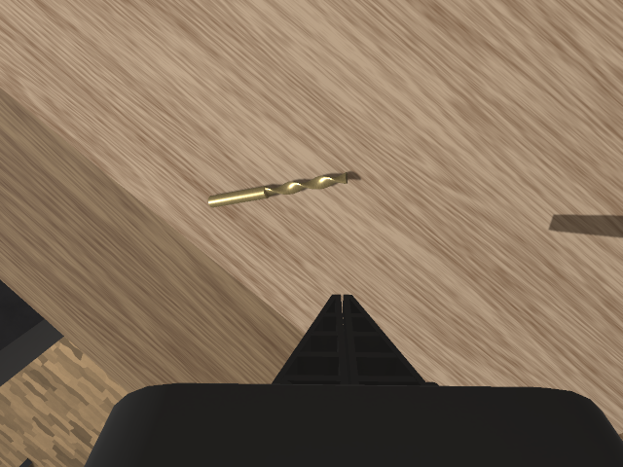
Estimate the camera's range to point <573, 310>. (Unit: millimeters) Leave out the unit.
217
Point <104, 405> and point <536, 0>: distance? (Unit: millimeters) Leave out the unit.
2248
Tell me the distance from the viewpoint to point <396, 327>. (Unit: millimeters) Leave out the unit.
251
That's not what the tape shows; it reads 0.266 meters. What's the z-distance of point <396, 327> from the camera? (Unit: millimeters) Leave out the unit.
266
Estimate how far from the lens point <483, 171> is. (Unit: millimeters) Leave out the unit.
214
